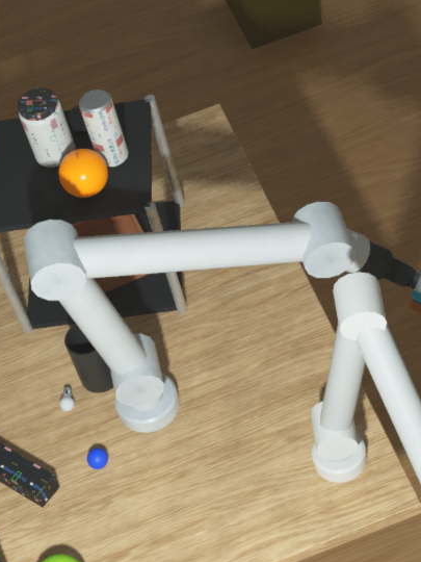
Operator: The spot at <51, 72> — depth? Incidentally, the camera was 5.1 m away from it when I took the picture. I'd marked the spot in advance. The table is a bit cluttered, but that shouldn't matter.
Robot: 5.1 m
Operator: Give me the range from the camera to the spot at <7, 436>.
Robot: 2.98 m
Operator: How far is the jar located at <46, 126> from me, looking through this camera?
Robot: 2.87 m
